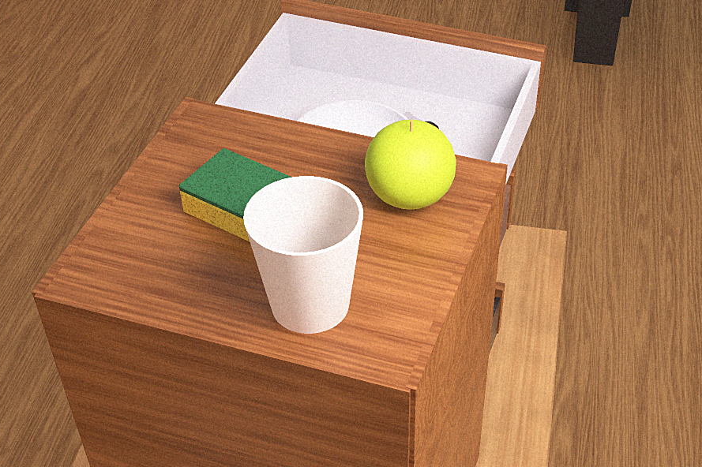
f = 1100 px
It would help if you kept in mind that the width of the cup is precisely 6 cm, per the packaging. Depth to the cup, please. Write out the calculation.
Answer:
Real size = 6.0 cm (given)
Edges: (259, 269), (359, 237)
Apparent size = sqrt((359 - 259)**2 + (269 - 237)**2) = 105 px
Depth = focal length * real size / apparent size = 1100 * 6.0 / 105 = 62.9 cm
